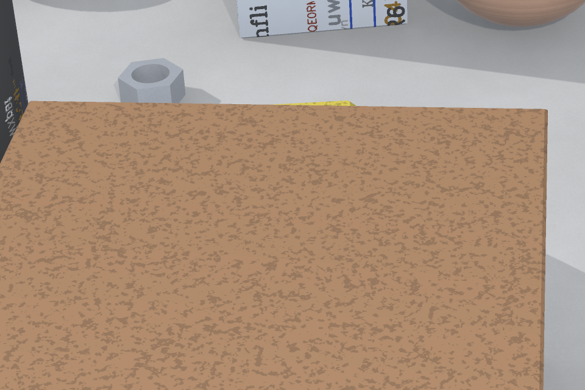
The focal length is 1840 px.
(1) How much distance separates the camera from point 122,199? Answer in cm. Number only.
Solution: 43.1
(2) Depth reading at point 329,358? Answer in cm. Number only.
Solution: 37.8
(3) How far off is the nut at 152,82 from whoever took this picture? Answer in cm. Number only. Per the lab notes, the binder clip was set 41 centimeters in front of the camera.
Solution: 63.1
